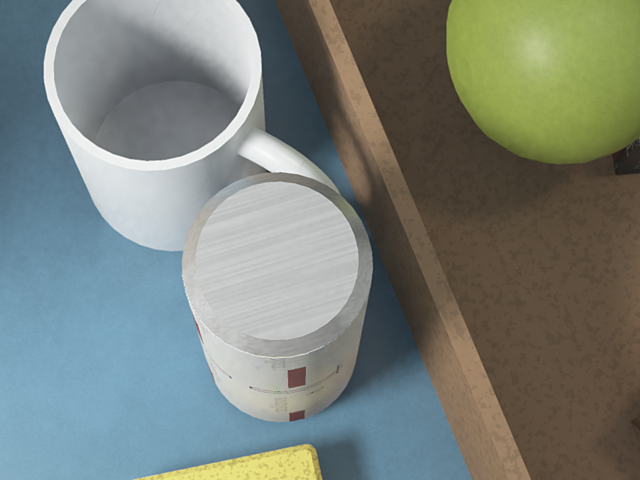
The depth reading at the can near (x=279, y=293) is 44cm.
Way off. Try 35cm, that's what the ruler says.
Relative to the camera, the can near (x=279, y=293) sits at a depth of 35cm.
